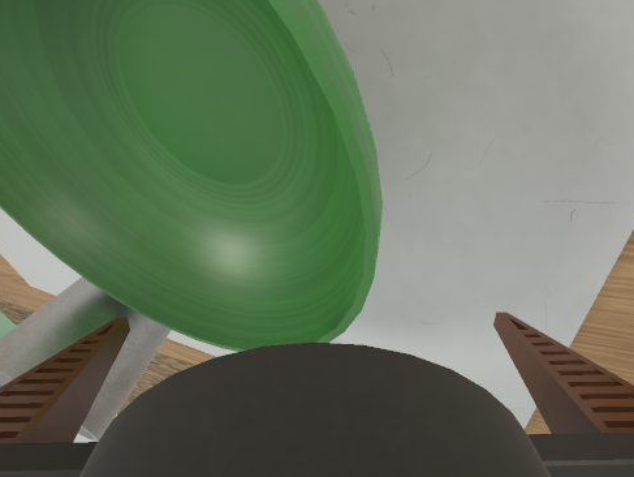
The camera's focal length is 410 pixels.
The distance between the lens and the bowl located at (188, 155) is 19 cm.
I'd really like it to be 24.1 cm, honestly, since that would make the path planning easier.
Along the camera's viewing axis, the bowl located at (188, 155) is 19 cm out.
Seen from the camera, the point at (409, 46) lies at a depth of 12.1 cm.
